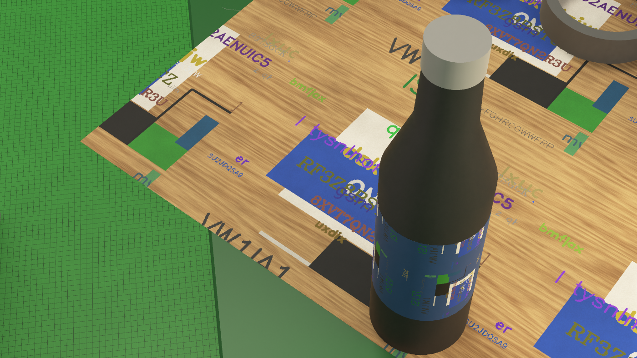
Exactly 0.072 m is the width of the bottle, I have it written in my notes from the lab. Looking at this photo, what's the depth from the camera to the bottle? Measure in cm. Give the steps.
True span = 7.2 cm (as stated)
Edge pixels: (379, 172), (494, 196)
Apparent span = √((494 − 379)² + (196 − 172)²) = 117 px
Focal length ≈ 1030 px
Depth = focal length × true span / apparent span = 1030 × 7.2 / 117 = 63.4 cm
